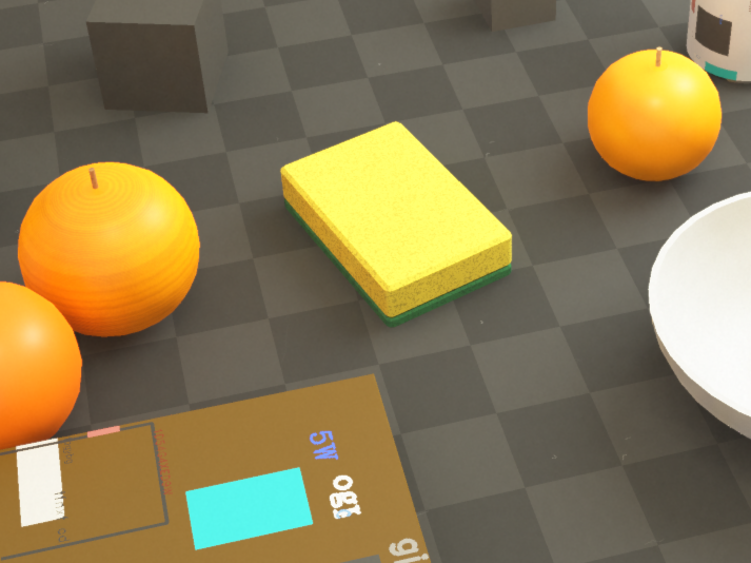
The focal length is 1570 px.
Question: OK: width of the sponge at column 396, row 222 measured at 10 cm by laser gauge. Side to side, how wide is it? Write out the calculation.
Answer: True span ≈ 10.0 cm (your figure)
So the width is 10.0 cm.
